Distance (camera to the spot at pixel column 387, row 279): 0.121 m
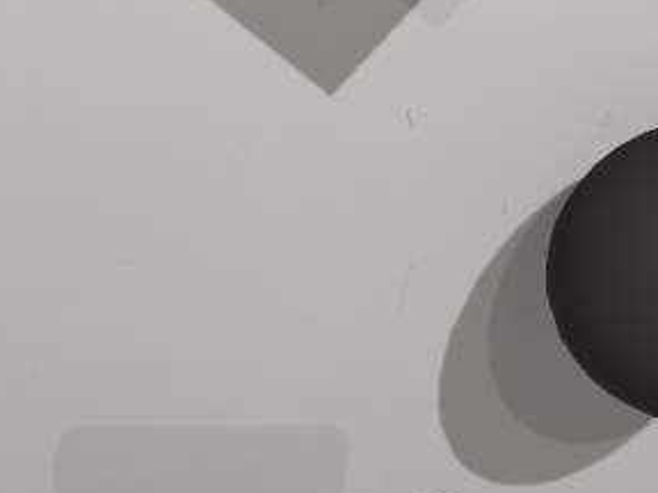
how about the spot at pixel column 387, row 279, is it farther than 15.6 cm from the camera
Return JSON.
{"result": false}
